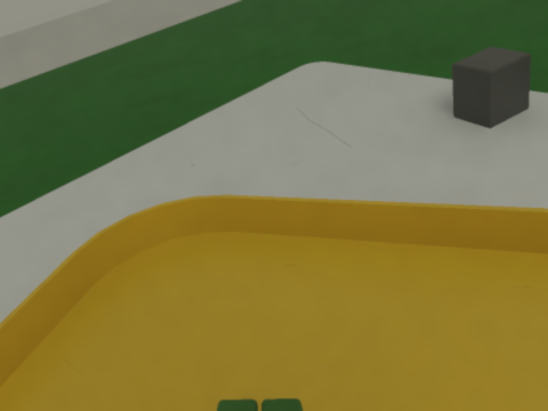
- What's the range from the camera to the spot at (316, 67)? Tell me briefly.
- The spot at (316, 67) has a depth from the camera of 47.3 cm.
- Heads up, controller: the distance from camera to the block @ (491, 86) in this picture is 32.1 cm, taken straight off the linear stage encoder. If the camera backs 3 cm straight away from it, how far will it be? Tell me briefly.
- It works out to 35.1 cm.
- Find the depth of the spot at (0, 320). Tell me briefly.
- Relative to the camera, the spot at (0, 320) sits at a depth of 26.5 cm.
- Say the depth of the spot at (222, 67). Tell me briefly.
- The z-distance from the camera to the spot at (222, 67) is 52.5 cm.
